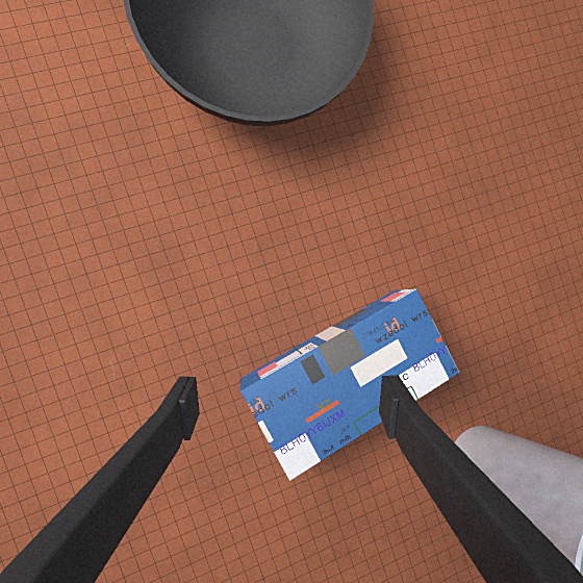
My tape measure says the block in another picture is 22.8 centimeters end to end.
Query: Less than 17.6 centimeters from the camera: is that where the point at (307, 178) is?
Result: No
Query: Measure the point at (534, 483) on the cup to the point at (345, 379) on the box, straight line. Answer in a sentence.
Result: Between the point at (534, 483) on the cup and the point at (345, 379) on the box, the distance is 11.6 centimeters.
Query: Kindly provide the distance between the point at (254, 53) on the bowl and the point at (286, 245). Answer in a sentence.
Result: The distance from the point at (254, 53) on the bowl to the point at (286, 245) is 13.7 centimeters.
